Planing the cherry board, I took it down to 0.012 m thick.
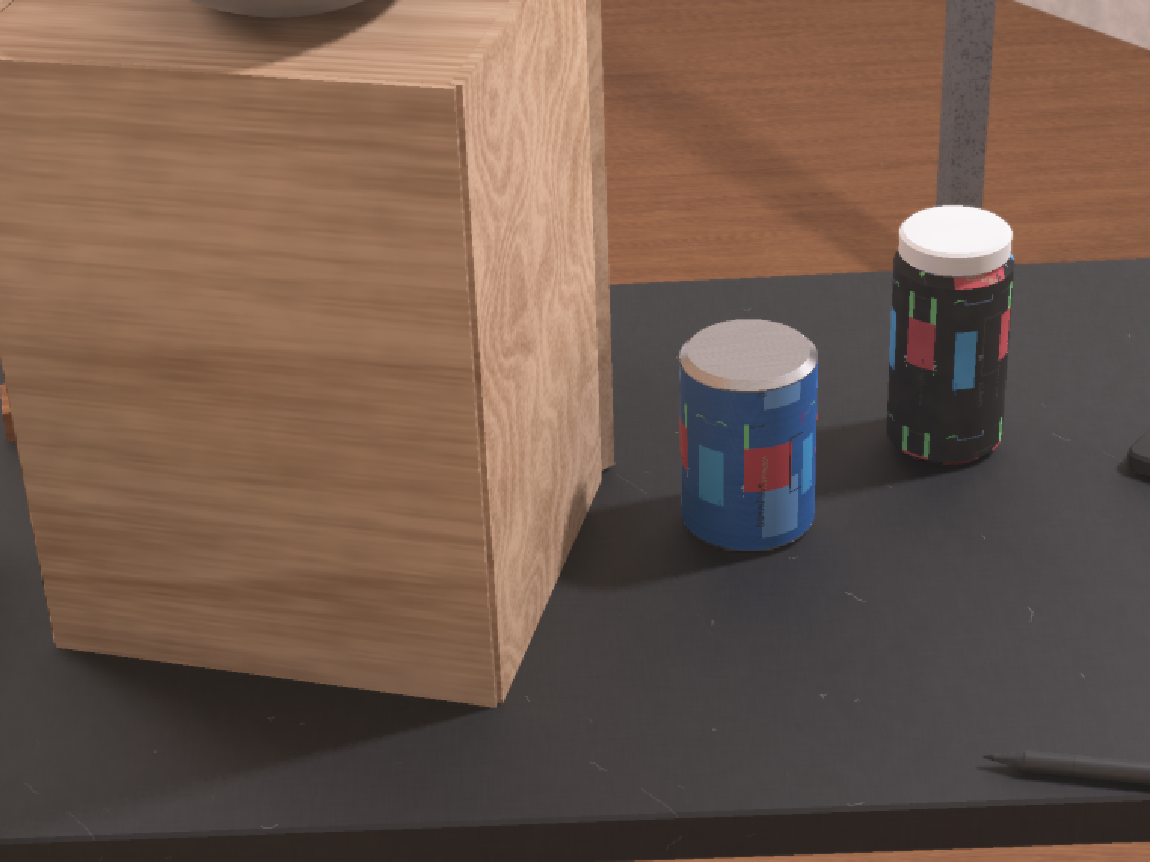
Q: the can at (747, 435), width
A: 0.07 m
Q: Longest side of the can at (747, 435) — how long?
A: 0.13 m
